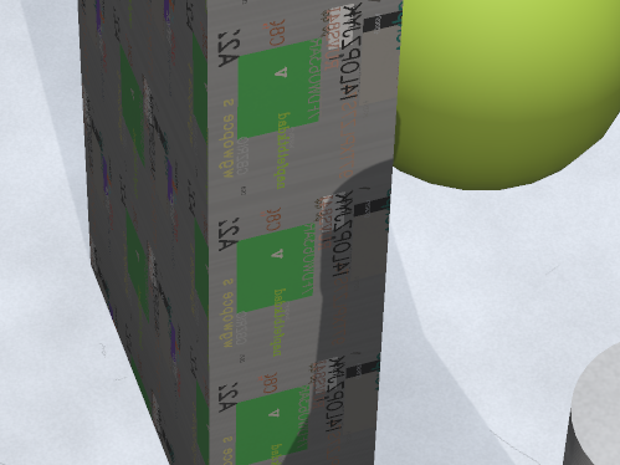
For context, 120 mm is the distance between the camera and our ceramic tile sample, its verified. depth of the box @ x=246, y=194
Depth: 585 mm.
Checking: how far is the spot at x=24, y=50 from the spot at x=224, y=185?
About 213 mm.
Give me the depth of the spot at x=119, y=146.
Around 658 mm.
